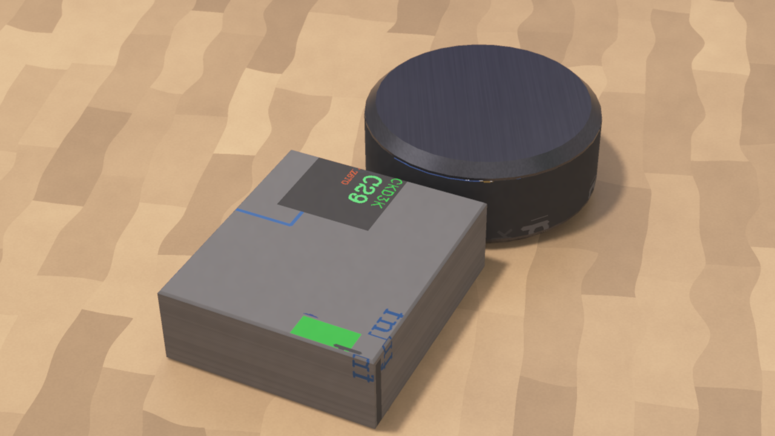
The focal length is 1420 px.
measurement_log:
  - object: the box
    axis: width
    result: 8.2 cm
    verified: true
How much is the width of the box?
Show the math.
Actual size = 8.2 cm (your figure)
Answer: 8.2 cm
